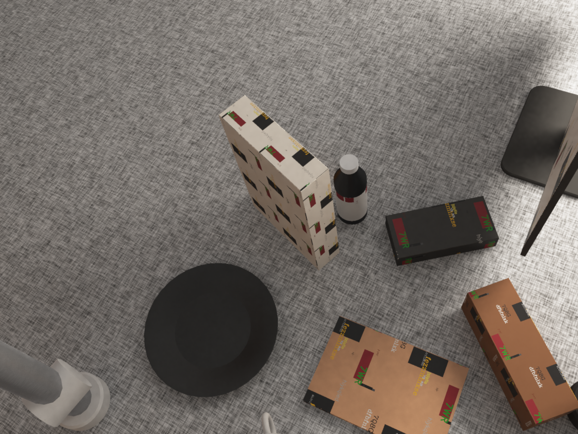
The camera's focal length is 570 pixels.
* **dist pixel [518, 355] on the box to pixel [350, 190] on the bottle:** 36 cm.
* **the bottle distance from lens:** 95 cm.
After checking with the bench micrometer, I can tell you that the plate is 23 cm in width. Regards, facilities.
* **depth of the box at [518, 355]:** 83 cm.
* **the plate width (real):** 23 cm.
